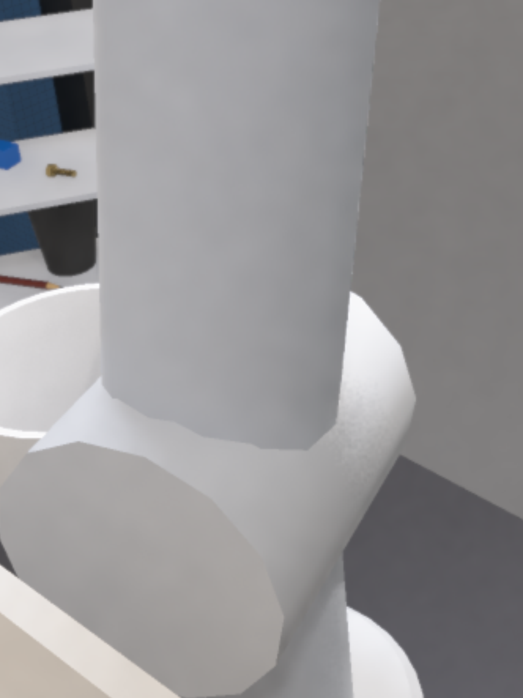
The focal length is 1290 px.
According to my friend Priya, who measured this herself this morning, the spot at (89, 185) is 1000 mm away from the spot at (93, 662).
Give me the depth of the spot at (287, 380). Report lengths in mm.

The distance from the camera to the spot at (287, 380) is 261 mm.

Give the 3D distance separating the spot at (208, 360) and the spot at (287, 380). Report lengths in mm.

The Euclidean distance from the spot at (208, 360) to the spot at (287, 380) measures 18 mm.

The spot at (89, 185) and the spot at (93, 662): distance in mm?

The distance from the spot at (89, 185) to the spot at (93, 662) is 1000 mm.

